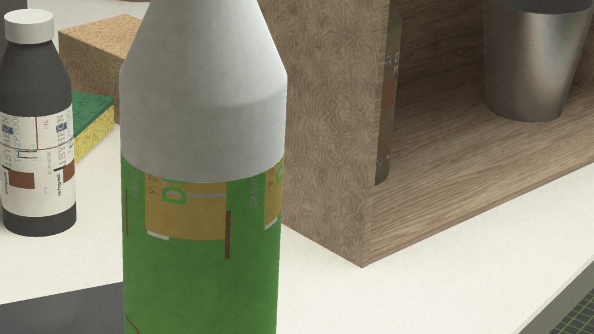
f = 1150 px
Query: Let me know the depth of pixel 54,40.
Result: 109.8cm
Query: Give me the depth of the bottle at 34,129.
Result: 72.3cm
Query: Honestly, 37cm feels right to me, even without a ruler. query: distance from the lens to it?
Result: 72.3cm
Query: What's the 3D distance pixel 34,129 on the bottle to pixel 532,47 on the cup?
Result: 40.9cm
